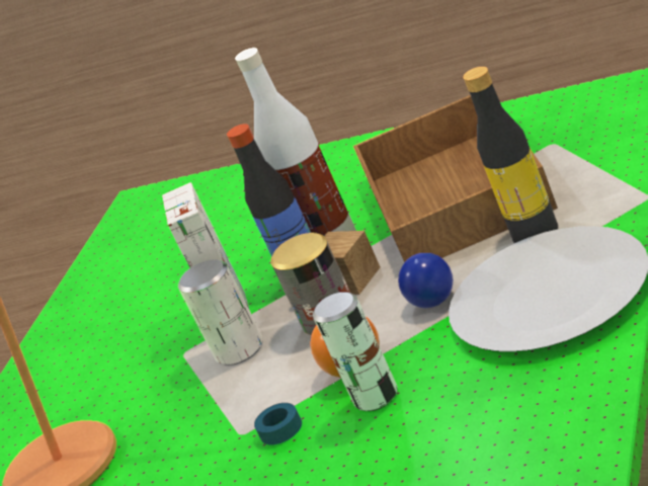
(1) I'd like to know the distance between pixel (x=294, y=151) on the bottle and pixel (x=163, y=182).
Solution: 0.56 metres
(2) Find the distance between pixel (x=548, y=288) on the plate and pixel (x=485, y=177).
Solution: 0.32 metres
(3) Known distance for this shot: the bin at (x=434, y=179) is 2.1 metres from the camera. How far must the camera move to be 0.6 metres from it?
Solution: 1.5 metres
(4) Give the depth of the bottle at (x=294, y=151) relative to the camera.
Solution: 1.95 metres
